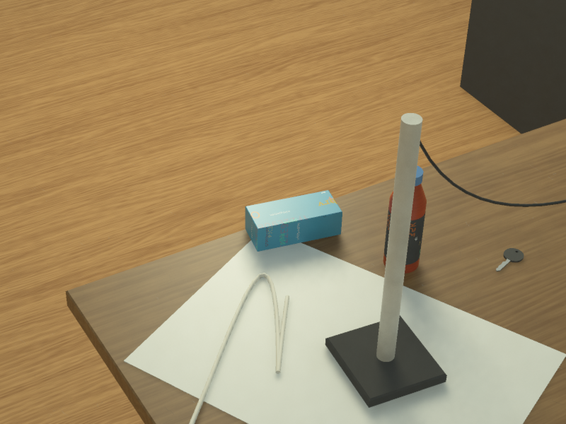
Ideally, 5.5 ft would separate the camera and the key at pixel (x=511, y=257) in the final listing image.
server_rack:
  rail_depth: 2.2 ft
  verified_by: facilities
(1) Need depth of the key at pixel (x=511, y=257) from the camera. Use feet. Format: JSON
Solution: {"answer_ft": 5.3}
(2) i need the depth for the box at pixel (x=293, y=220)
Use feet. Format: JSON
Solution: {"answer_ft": 5.2}
